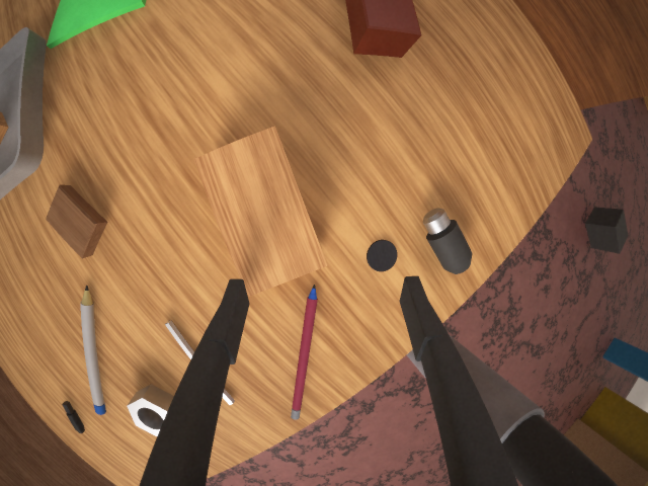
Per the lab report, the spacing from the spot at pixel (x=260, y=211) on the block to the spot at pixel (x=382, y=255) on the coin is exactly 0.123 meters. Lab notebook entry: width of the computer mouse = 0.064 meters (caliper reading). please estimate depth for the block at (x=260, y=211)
0.191 meters
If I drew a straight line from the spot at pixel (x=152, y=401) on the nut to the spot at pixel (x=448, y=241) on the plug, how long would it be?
0.334 meters
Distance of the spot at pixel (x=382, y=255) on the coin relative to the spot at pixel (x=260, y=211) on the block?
0.123 meters
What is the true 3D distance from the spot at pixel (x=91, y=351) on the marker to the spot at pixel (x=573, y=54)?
0.957 meters
